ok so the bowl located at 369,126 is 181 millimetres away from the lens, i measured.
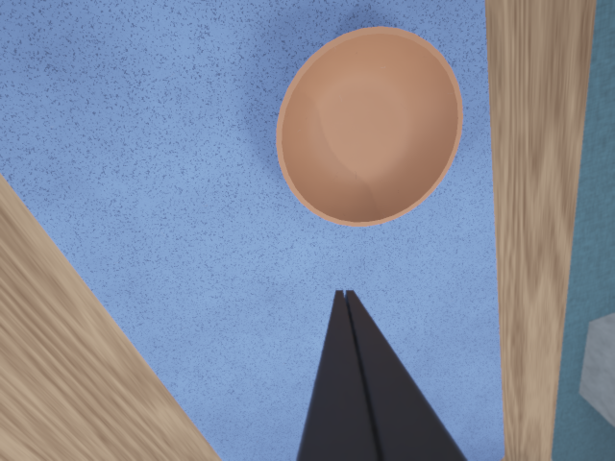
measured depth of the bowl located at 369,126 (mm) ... 181
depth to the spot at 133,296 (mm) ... 203
